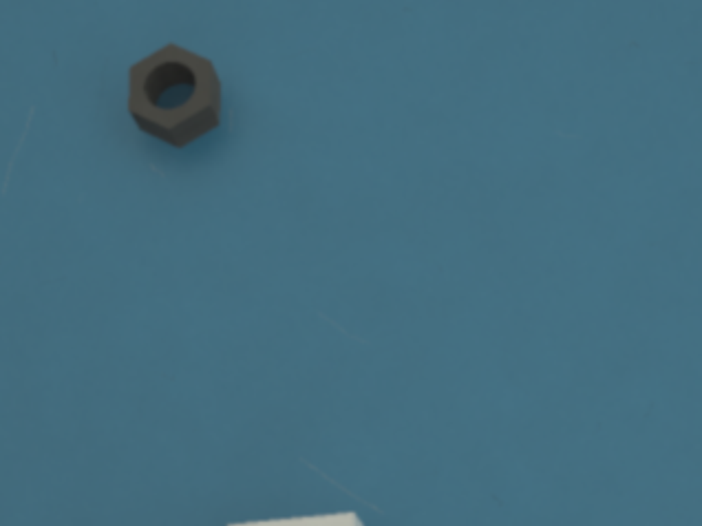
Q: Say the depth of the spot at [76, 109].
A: 266 mm
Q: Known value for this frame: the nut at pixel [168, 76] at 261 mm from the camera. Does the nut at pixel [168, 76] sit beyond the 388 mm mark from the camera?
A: nope
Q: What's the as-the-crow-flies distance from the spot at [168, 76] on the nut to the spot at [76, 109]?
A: 25 mm
